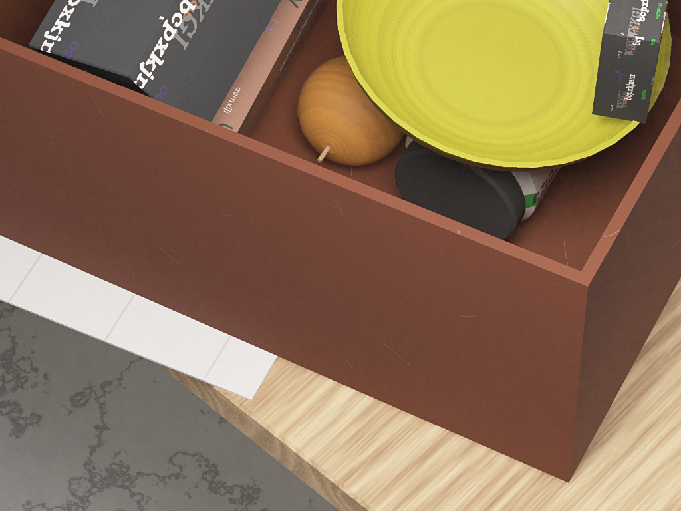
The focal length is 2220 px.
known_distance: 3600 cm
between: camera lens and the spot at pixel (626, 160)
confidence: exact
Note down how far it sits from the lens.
I think there's been a mix-up: it looks like 122.2 cm, not 3600 cm.

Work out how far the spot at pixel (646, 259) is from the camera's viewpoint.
Approx. 107.2 cm

